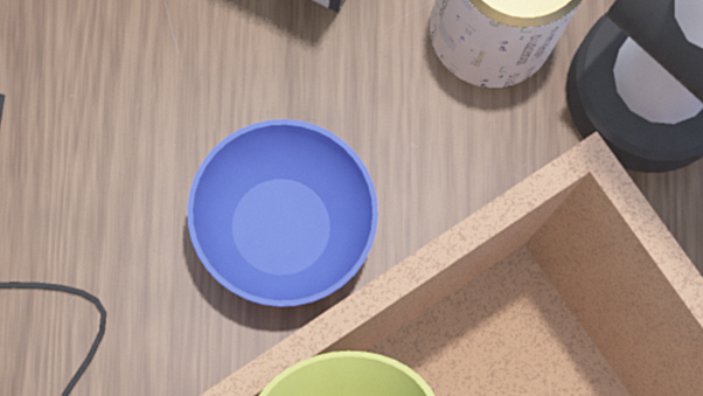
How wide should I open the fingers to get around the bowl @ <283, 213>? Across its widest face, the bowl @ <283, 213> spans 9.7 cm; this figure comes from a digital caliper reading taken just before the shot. 9.7 cm
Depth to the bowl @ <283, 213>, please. Approximately 80 cm
